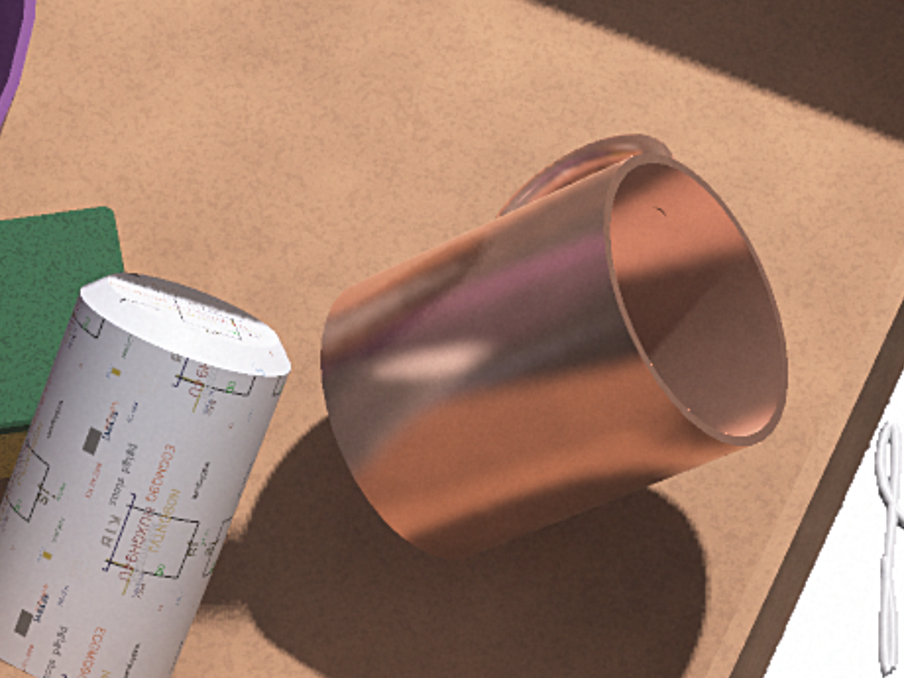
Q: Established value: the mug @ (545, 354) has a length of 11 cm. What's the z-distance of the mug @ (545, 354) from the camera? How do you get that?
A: Actual size = 11.0 cm (your figure)
Endpoints: (333, 427), (759, 259)
Size in pixels = sqrt((759 - 333)**2 + (427 - 259)**2) = 458 px
Focal length ~ 3830 px
Distance from the camera = focal length * actual size / size in pixels = 3830 * 11.0 / 458 = 92.0 cm
